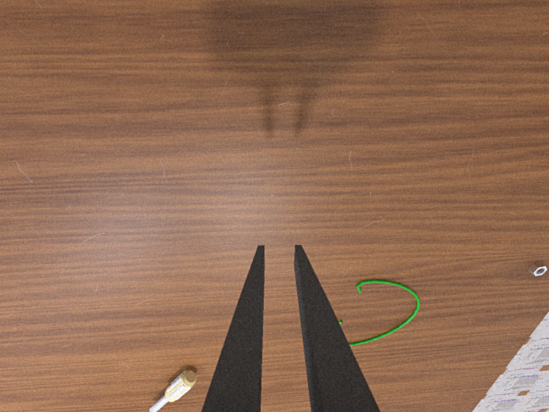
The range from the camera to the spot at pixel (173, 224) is 21.4 centimetres.
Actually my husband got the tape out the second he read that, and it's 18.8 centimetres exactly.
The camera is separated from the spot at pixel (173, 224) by 18.8 centimetres.
